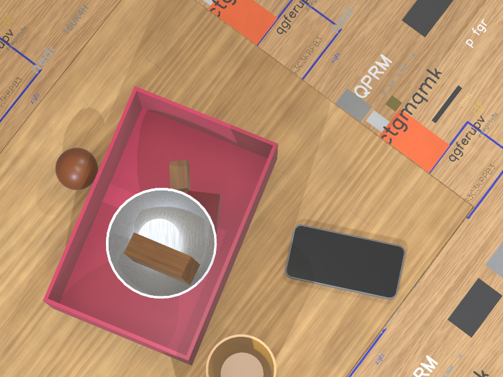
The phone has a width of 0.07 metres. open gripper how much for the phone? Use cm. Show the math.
Real size = 7.0 cm (your figure)
There's nothing to calculate: the width is 7.0 cm.
